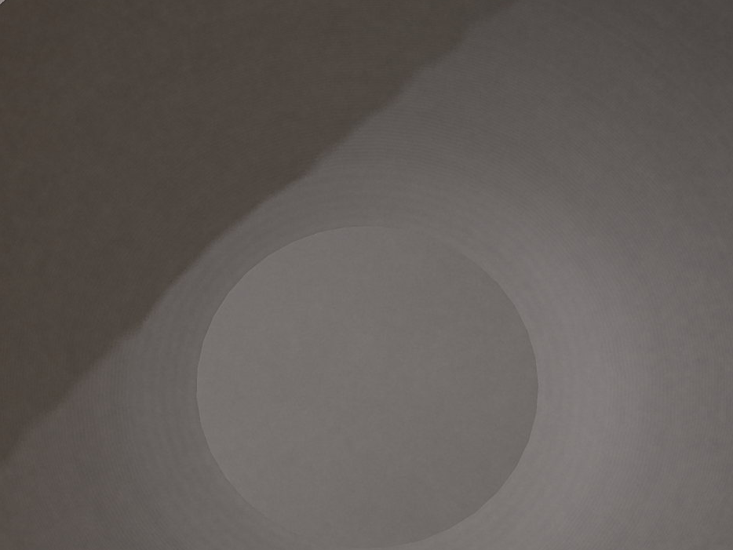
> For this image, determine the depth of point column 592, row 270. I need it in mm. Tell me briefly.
Point column 592, row 270 sits about 267 millimetres away.
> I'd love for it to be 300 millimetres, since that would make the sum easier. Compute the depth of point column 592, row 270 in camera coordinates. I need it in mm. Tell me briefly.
Maybe 267 millimetres.
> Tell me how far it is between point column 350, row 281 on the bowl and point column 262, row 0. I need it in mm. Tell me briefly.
It comes to 67 millimetres.
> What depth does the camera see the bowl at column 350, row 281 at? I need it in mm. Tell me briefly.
Approximately 273 millimetres.
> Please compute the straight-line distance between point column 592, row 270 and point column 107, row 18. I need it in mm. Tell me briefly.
About 120 millimetres, straight-line.
